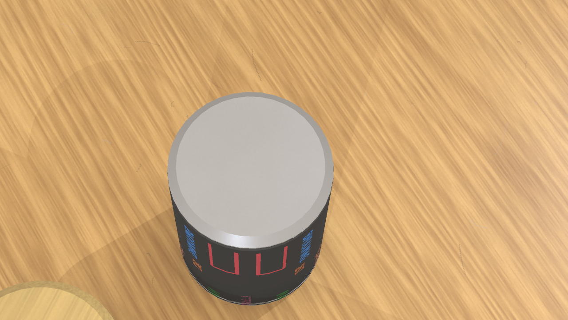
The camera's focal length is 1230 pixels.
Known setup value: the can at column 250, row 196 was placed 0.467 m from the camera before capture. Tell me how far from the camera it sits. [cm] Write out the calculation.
Distance from the camera ≈ 46.7 cm (given)
There's nothing to calculate: the depth is 46.7 cm.
